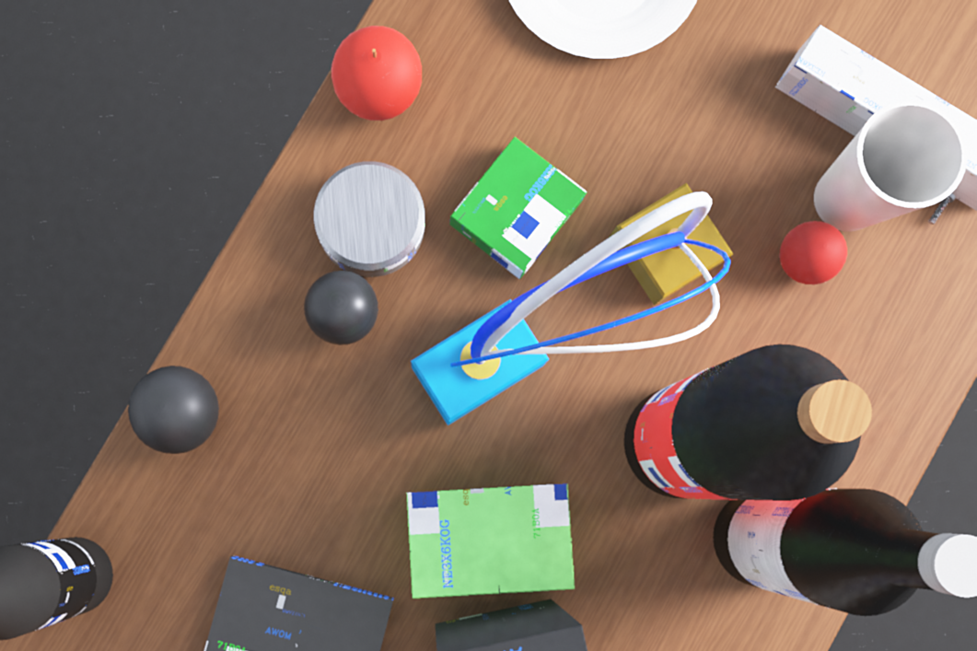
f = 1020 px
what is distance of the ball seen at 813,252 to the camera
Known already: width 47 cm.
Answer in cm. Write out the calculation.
47 cm can't be right, so I'll go by the picture.
Real span: about 4.7 cm
Opposite edges: (780, 252), (846, 252)
Apparent span = 846 - 780 = 66 px
Distance from the camera = focal length * real span / apparent span = 1020 * 4.7 / 66 = 72.6 cm
